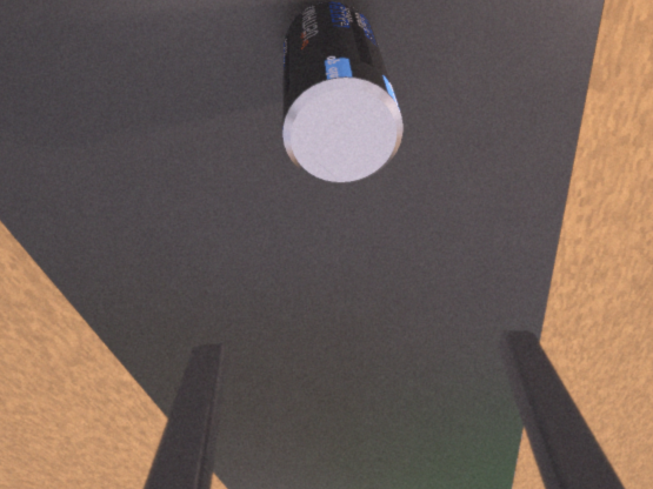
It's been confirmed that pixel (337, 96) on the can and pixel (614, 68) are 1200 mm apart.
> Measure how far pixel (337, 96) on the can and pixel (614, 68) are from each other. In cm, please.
120
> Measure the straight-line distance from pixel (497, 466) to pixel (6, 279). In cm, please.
144.8
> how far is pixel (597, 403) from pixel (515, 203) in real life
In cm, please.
228.4
